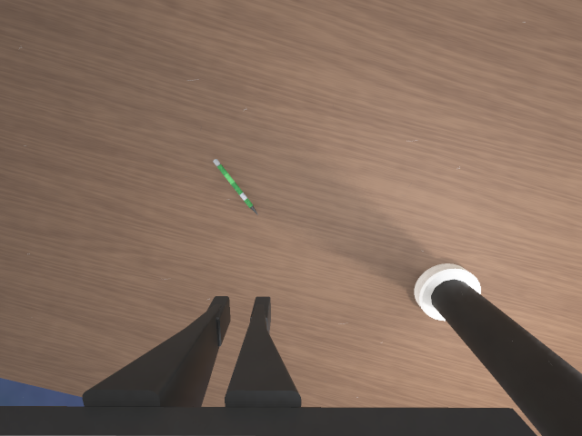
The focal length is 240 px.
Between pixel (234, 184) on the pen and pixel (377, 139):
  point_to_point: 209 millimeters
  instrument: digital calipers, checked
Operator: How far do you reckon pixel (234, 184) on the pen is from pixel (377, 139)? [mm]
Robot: 209
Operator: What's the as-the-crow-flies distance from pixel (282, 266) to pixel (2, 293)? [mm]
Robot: 494
